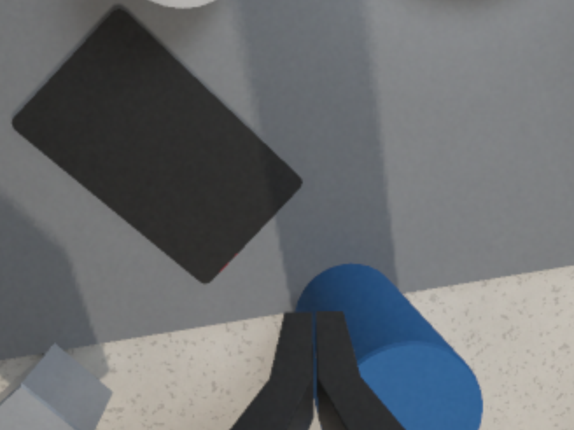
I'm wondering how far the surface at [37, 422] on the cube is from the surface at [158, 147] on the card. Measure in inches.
3.7 inches.
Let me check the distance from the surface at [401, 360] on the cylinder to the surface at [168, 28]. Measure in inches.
5.1 inches.
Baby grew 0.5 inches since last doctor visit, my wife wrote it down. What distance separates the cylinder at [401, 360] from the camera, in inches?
4.6 inches.
